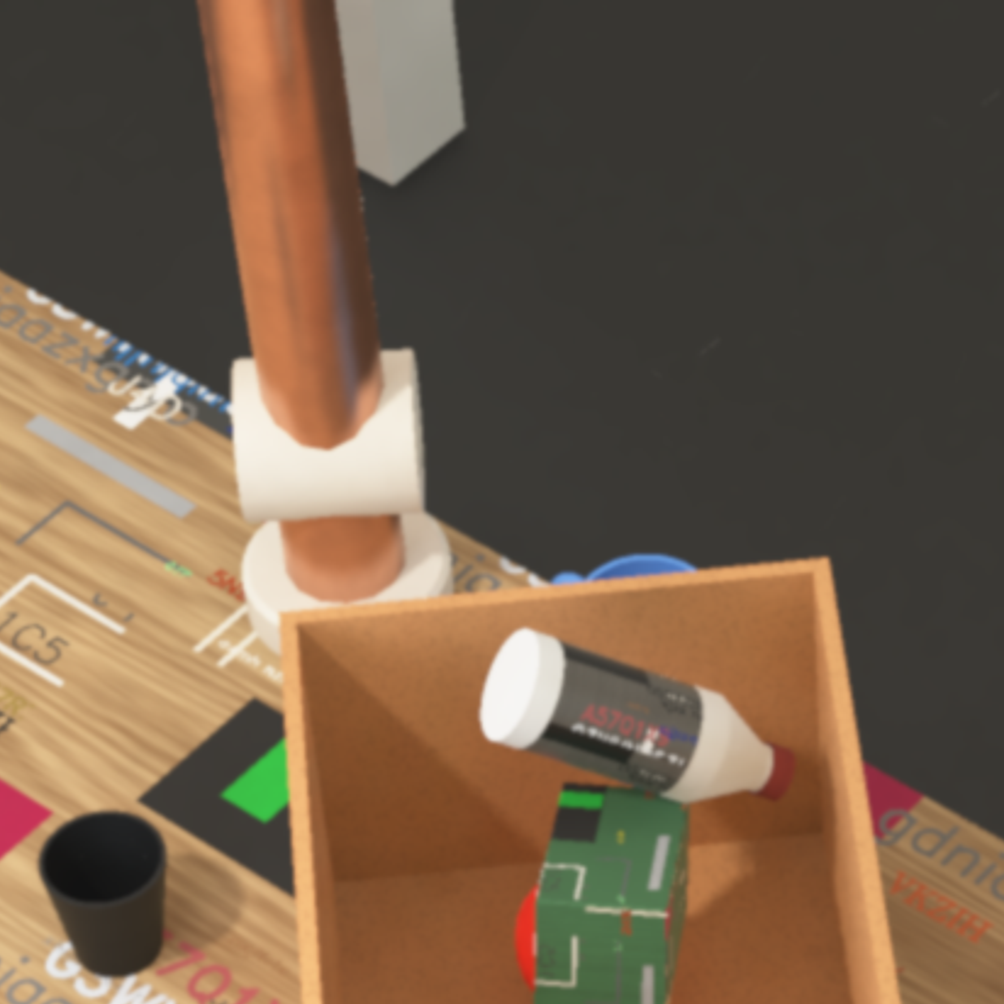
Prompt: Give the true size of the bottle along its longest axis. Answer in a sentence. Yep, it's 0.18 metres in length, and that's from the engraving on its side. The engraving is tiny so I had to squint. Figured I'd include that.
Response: It's 0.18 metres long.

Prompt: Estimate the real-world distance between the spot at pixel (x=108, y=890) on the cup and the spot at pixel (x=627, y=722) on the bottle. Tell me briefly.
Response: Straight line: 0.39 metres.

